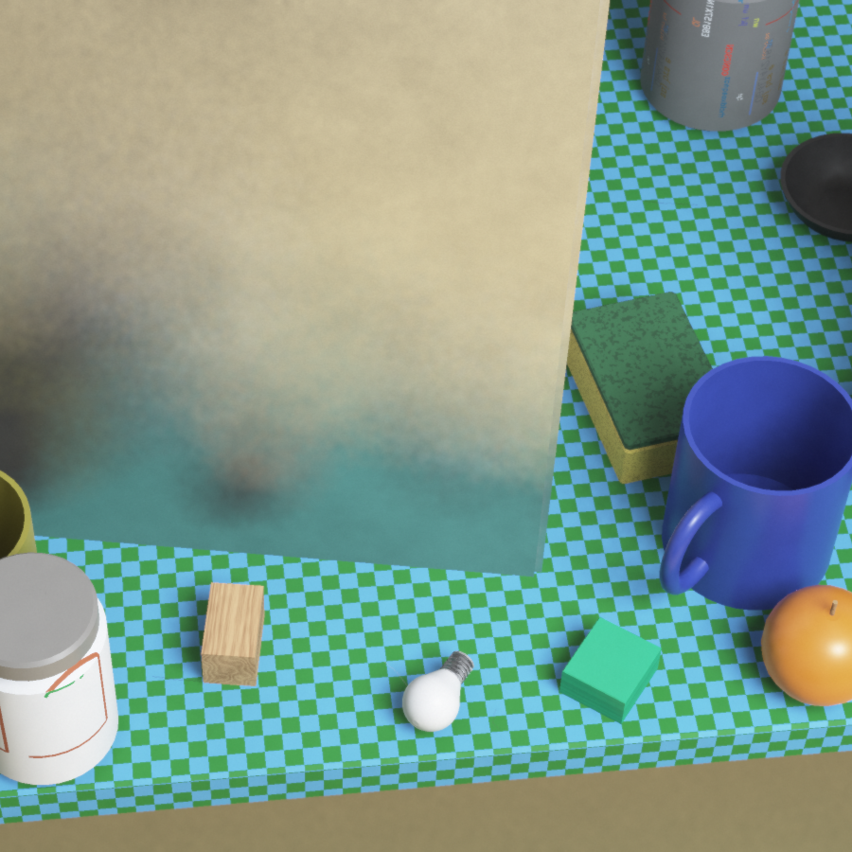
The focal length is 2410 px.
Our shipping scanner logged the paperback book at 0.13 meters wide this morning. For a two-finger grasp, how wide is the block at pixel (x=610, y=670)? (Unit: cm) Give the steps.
Depth ≈ 122.8 cm
Opposite edges: (575, 652), (644, 687)
Apparent size = √((644 - 575)² + (687 - 652)²) = 77 px
Real size = depth · apparent size / focal length = 122.8 · 77 / 2410 = 3.9 cm
